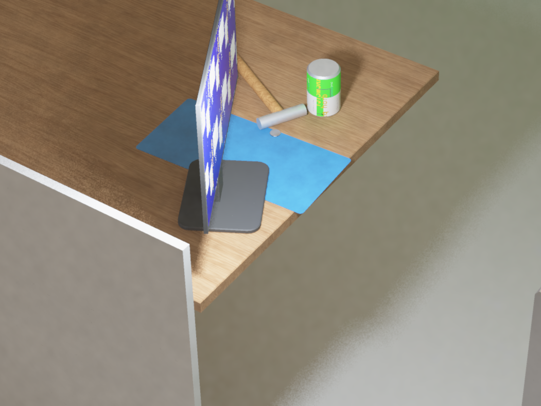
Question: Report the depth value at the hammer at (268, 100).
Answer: Estimated at 3.57 m.

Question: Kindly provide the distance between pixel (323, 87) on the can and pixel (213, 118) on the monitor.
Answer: approx 0.48 m

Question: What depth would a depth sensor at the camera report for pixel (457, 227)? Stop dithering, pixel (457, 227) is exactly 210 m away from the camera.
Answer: It looks closer to 4.37 m, so I'd double-check that 210 m.

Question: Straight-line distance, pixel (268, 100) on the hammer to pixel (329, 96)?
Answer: That's roughly 0.14 m.

